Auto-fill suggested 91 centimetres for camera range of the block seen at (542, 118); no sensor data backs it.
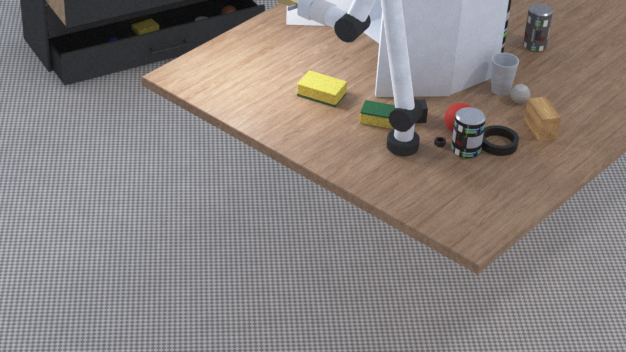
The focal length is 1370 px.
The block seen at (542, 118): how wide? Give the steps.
Distance from the camera ≈ 347.8 cm
Edges: (529, 127), (555, 109)
Apparent span = √((555 - 529)² + (127 - 109)²) = 32 px
Physical span = distance from the camera · apparent span / focal length = 347.8 · 32 / 1370 = 8.1 cm
